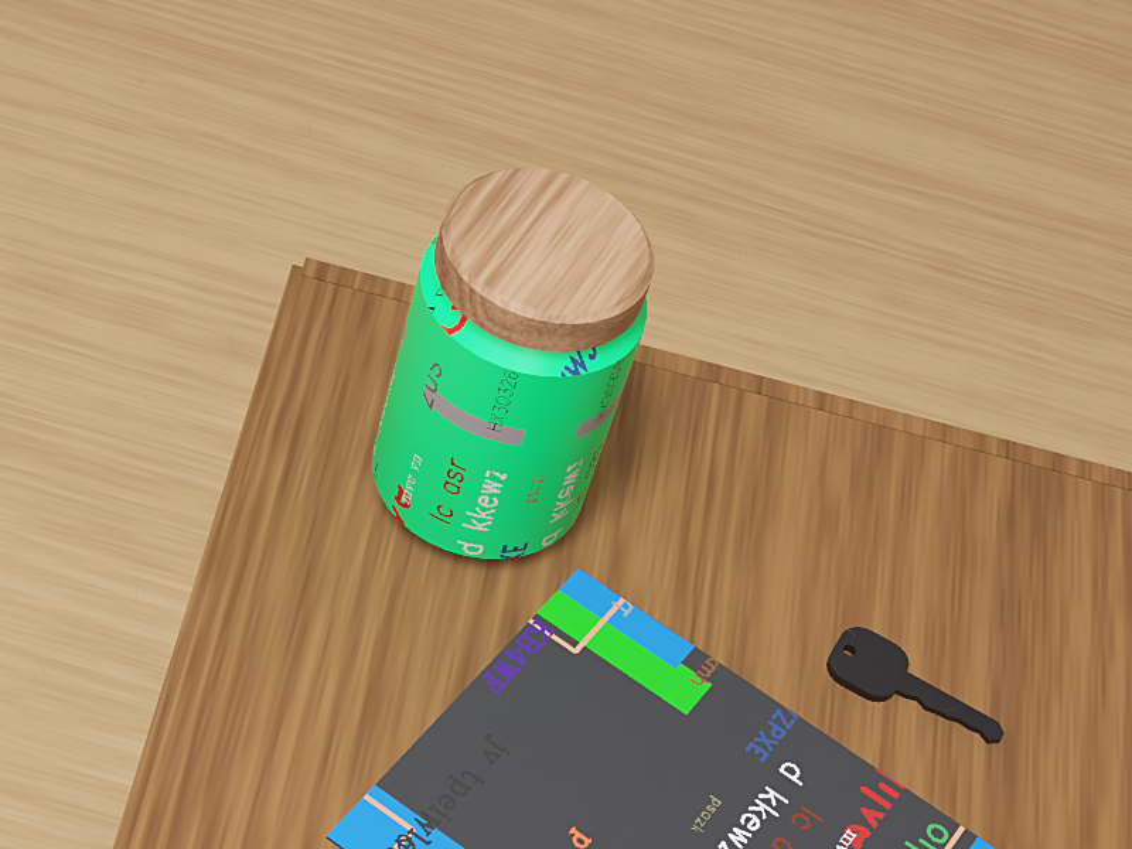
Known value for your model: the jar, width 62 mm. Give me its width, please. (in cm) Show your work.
True span ≈ 6.2 cm (from the question)
There's nothing to calculate: the width is 6.2 cm.
